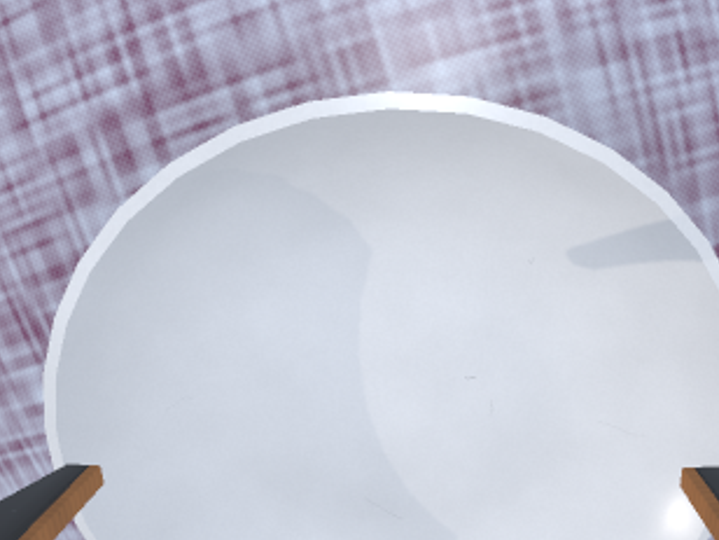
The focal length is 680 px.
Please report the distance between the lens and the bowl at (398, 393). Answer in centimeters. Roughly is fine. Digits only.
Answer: 17
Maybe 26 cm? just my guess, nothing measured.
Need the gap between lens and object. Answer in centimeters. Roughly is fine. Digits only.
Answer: 17
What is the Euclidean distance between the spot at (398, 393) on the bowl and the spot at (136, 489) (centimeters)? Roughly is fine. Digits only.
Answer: 7
